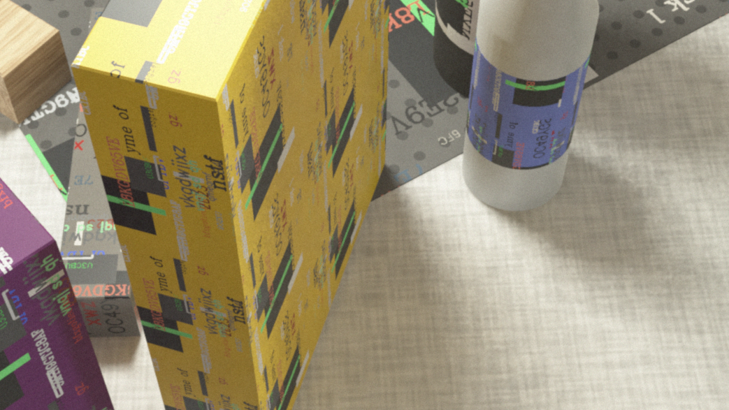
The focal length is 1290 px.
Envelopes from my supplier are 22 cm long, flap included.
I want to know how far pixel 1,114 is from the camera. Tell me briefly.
Relative to the camera, pixel 1,114 sits at a depth of 79 cm.

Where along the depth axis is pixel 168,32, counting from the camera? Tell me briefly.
Along the camera's viewing axis, pixel 168,32 is 43.2 cm out.

